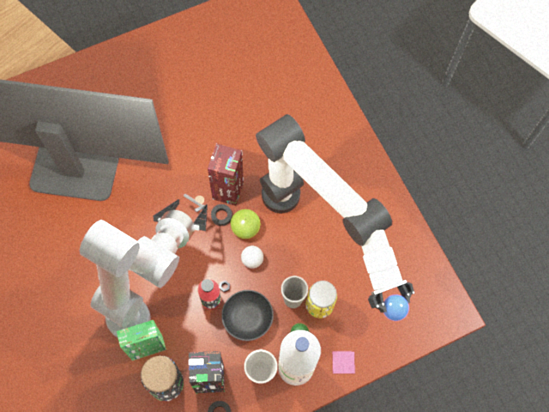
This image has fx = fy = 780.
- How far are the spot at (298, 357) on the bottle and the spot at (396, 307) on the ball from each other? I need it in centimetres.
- About 25 cm
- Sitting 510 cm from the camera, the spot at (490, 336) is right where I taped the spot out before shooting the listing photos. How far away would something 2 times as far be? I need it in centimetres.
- 1020 cm
